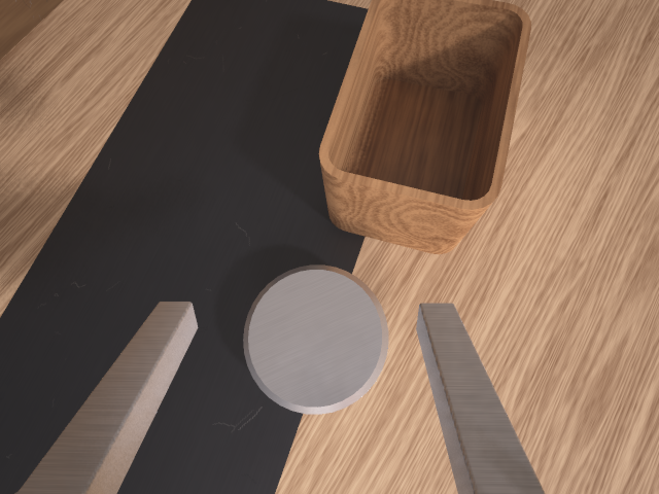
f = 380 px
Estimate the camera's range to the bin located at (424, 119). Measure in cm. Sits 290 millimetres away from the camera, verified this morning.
29 cm
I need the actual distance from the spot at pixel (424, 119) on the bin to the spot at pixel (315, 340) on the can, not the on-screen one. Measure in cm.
around 18.7 cm
